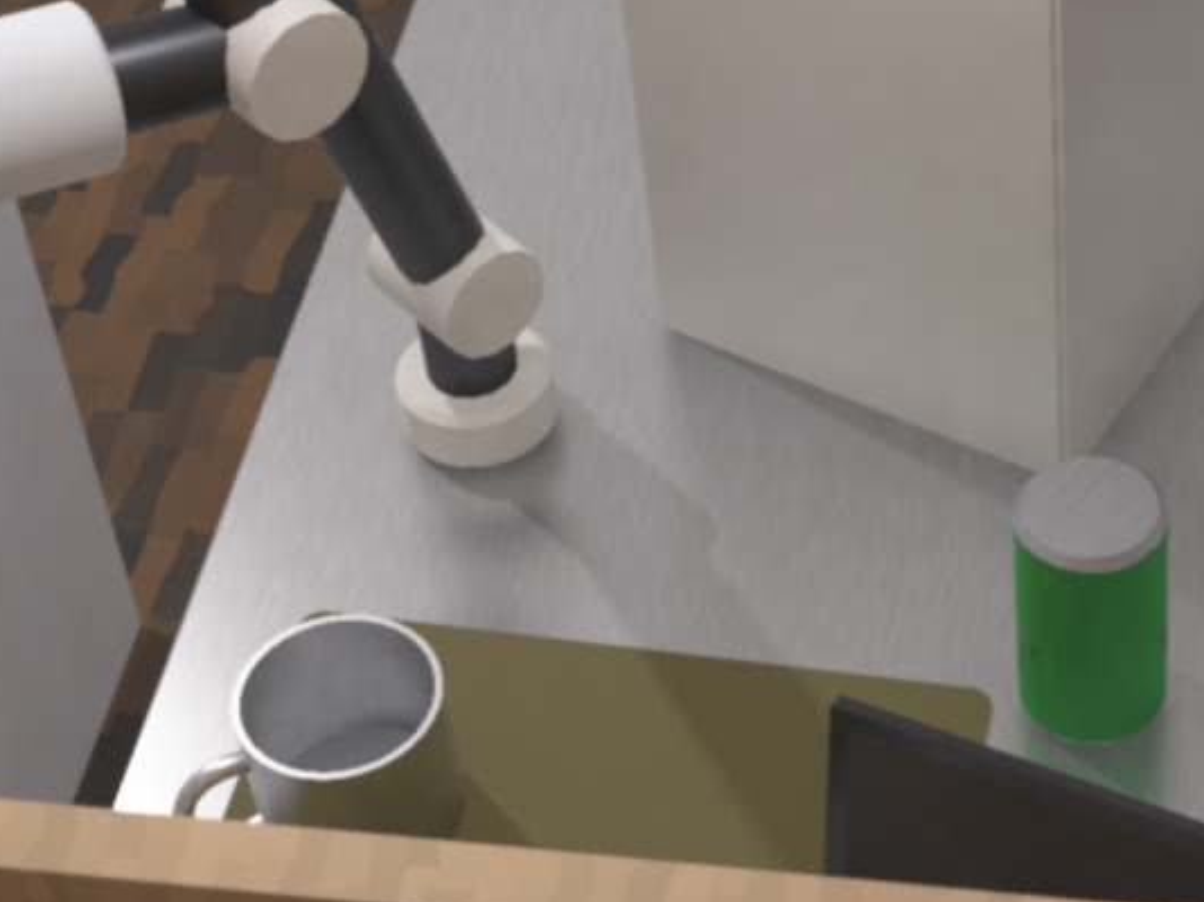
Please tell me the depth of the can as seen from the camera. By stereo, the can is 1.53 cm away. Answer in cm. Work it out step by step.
1.53 cm can't be right, so I'll go by the picture.
Physical size ≈ 6.4 cm
Endpoints: (1015, 599), (1166, 599)
Size in pixels = 1166 − 1015 = 151 px
Focal length ≈ 3590 px
Distance = focal length × physical size / size in pixels = 3590 × 6.4 / 151 = 152.2 cm
